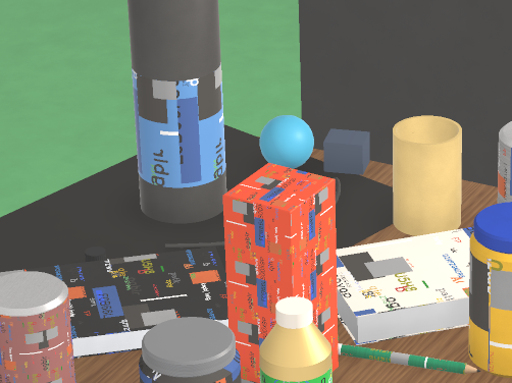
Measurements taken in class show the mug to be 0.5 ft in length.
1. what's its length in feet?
0.5
